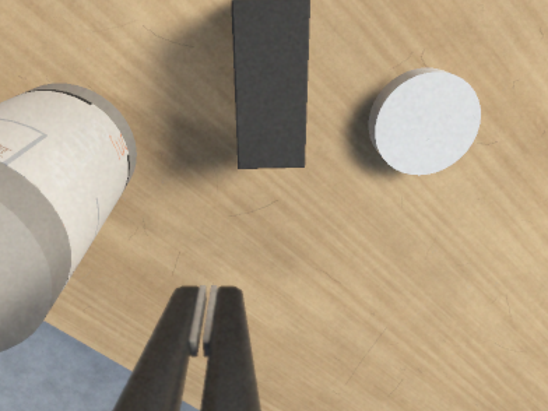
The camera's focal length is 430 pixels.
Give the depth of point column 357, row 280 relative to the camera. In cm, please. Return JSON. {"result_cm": 26.4}
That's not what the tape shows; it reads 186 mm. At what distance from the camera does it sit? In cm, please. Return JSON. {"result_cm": 18.6}
